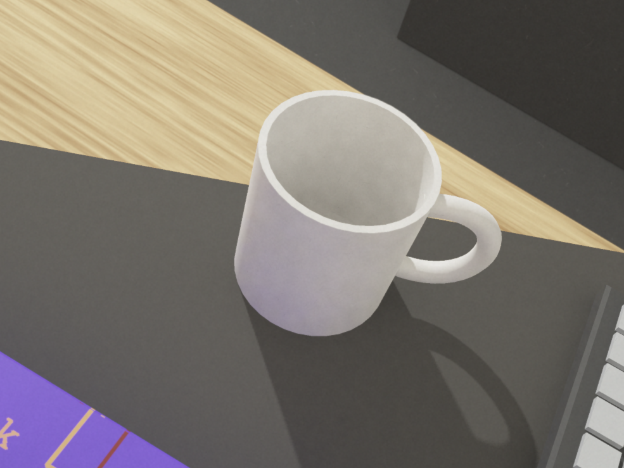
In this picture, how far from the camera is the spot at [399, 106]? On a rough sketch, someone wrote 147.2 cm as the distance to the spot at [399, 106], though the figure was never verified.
Roughly 150.3 cm.
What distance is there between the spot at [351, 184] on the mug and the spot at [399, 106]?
Approximately 121.3 cm.
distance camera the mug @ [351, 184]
32.7 cm from the camera.
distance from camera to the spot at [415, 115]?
Around 149.8 cm.
